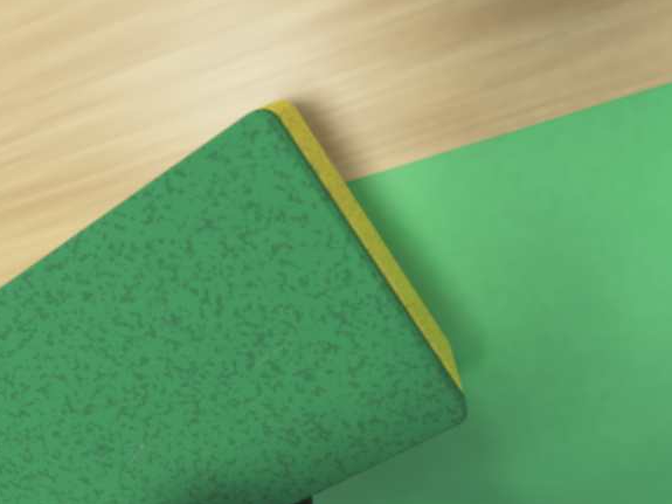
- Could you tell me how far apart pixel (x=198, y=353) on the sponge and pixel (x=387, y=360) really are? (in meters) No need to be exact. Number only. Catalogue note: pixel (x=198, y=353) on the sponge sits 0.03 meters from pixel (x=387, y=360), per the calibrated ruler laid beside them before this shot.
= 0.03
